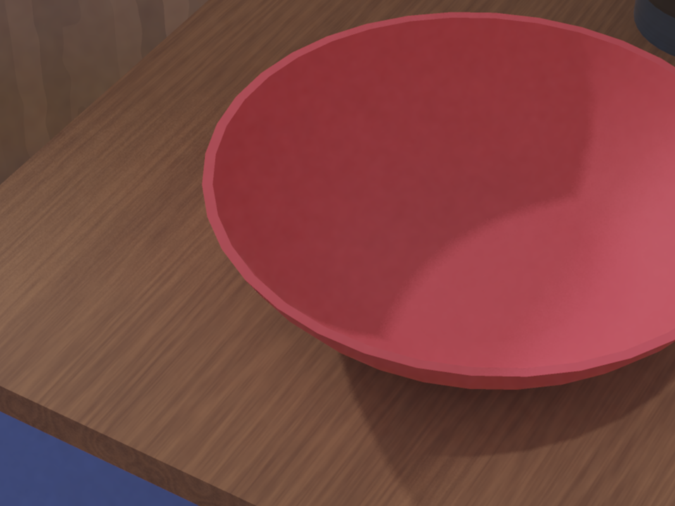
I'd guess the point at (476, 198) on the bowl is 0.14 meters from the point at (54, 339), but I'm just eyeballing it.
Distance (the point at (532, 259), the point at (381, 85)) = 0.077 meters
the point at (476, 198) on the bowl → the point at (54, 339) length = 0.138 meters
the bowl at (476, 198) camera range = 0.563 meters
